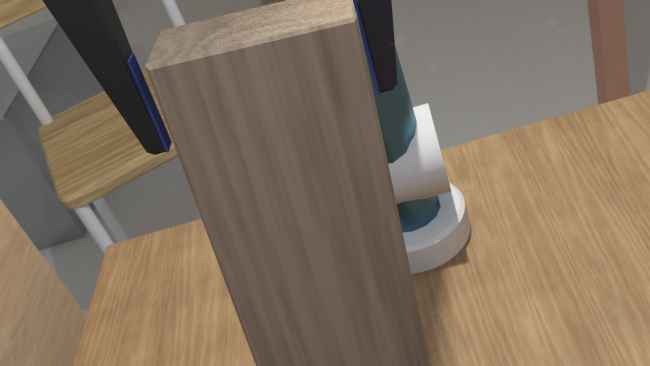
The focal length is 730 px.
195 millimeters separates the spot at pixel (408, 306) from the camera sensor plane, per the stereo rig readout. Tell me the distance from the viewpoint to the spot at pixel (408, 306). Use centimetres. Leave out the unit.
19.5
